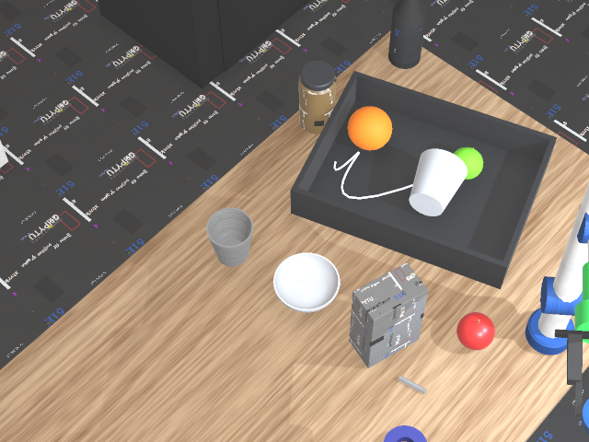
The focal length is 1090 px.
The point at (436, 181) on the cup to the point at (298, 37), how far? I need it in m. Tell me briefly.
The distance is about 1.62 meters.
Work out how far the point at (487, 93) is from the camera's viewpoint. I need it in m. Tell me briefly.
Around 2.14 meters.
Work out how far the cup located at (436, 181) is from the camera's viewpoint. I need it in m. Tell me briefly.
Its depth is about 1.92 meters.
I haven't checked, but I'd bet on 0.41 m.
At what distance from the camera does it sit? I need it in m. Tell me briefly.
That's 1.92 meters.
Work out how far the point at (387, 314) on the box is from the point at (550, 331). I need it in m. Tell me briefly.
Around 0.3 meters.
